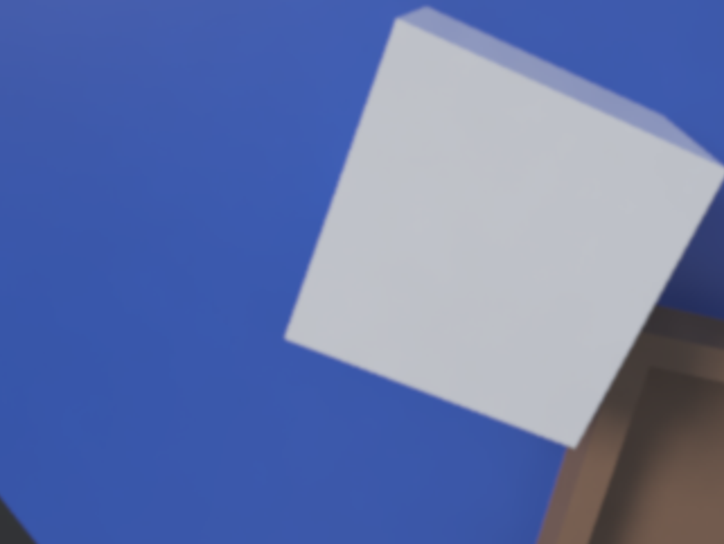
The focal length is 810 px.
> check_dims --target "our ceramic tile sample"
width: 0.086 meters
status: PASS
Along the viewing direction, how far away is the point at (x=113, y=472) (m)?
About 0.202 meters.

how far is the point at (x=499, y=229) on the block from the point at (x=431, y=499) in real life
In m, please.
About 0.097 meters.

